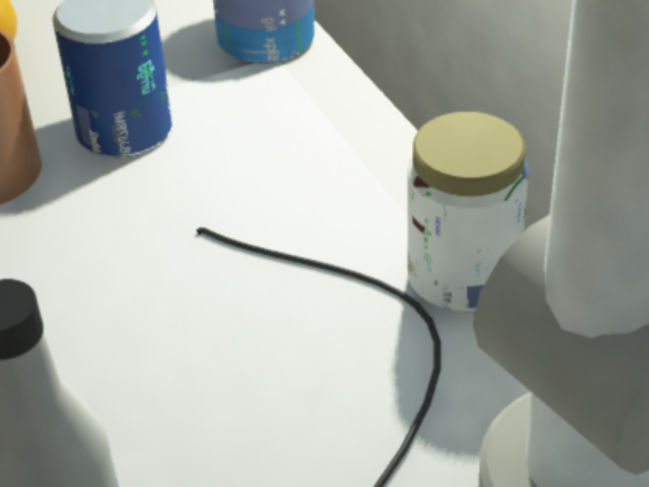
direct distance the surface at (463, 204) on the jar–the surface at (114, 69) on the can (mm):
290
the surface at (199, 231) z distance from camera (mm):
901
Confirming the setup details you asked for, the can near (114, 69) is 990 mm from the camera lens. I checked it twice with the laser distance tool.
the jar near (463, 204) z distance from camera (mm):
836
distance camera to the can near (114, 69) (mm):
990
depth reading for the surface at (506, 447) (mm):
770
